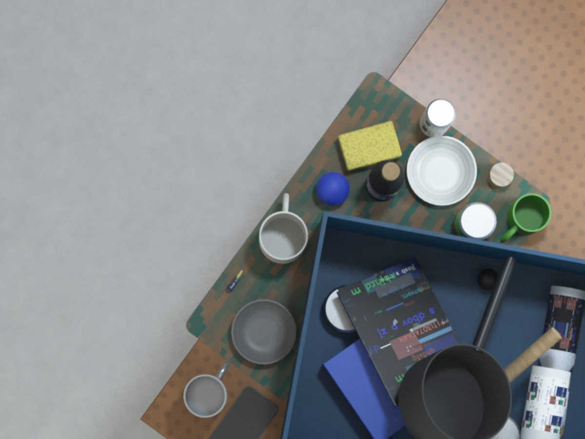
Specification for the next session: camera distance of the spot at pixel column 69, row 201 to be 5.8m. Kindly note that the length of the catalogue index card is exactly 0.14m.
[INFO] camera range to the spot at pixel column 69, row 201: 4.33m.
